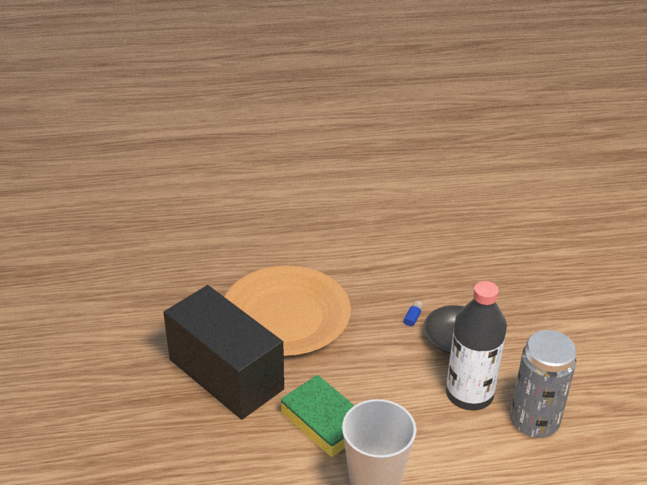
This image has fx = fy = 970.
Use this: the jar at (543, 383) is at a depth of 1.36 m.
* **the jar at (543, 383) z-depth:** 1.36 m
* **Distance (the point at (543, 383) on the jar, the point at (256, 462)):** 0.43 m
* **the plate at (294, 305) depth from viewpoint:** 1.65 m
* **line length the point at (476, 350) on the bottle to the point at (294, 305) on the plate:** 0.37 m
